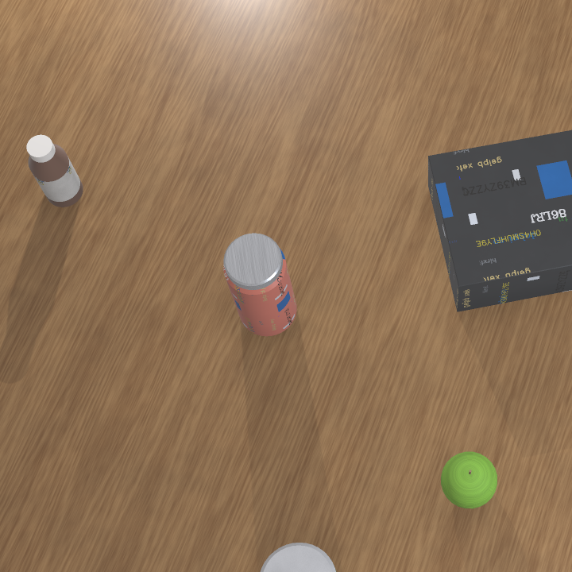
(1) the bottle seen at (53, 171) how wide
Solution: 0.04m
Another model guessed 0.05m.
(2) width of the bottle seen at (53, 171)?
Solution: 0.04m
